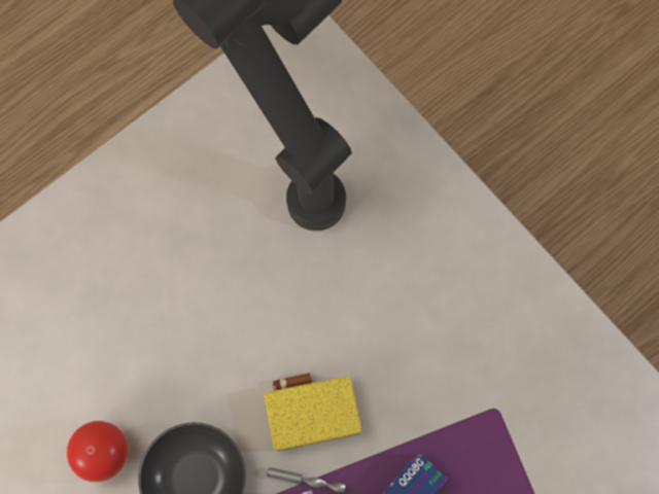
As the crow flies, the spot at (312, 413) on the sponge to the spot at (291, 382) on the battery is 0.052 metres.
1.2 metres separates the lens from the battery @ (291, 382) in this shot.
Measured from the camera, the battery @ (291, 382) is 1.2 metres away.
